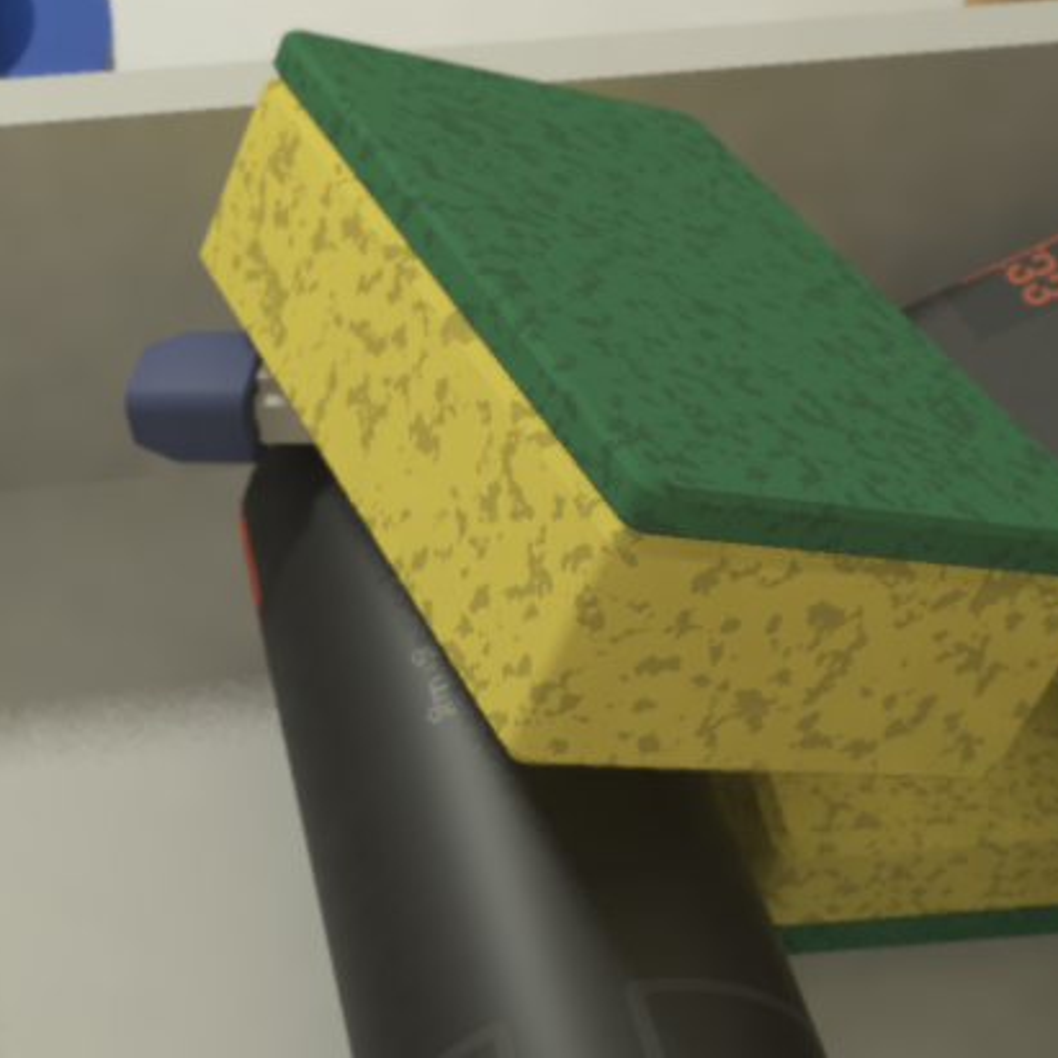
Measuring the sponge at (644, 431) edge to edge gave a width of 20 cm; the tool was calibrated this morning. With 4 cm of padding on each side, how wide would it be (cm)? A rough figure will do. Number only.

28

